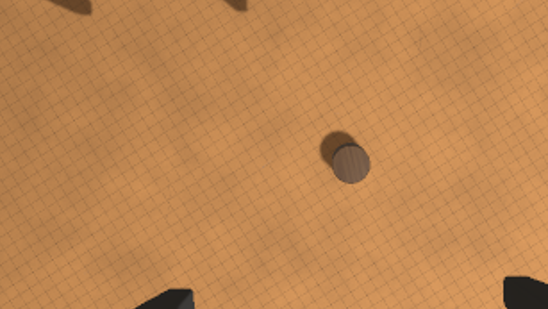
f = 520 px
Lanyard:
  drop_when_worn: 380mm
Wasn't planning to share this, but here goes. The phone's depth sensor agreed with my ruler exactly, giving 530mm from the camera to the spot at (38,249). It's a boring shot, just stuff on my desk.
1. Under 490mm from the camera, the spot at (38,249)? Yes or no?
No
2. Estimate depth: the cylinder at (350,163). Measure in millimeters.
460
